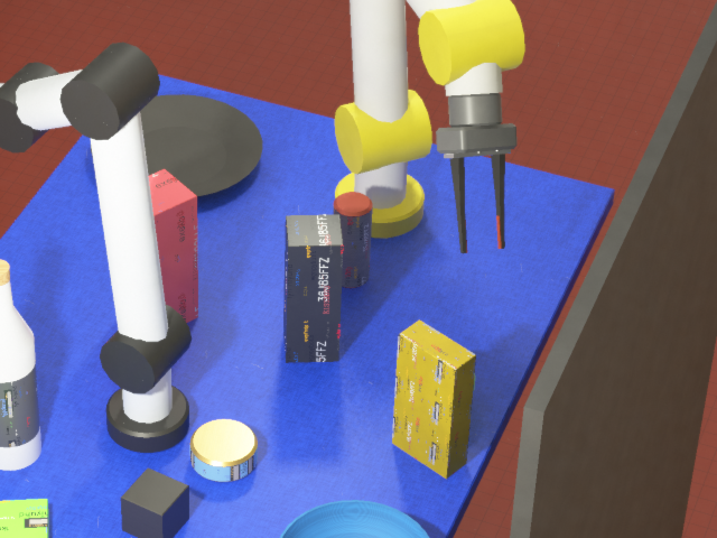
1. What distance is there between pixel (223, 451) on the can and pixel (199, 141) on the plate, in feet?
2.2 feet
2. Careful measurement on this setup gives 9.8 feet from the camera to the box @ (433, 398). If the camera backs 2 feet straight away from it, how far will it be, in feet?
11.8 feet
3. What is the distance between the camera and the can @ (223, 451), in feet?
9.9 feet
